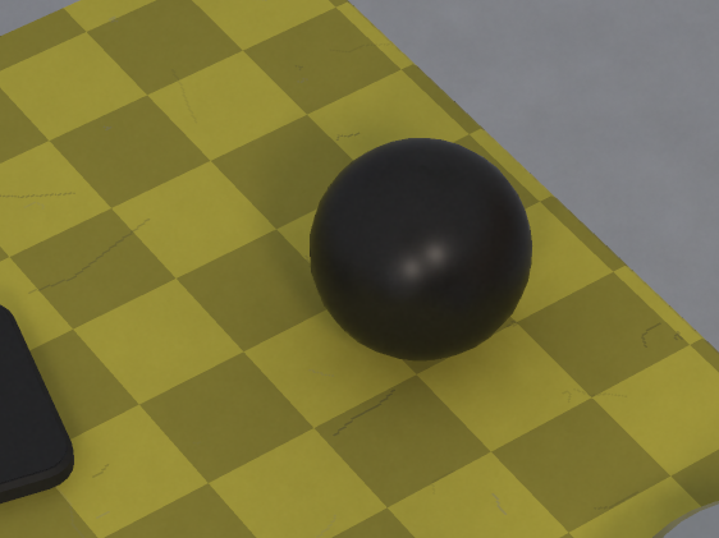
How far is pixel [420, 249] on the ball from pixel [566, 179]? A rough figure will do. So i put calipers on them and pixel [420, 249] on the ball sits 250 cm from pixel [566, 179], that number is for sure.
250 cm.
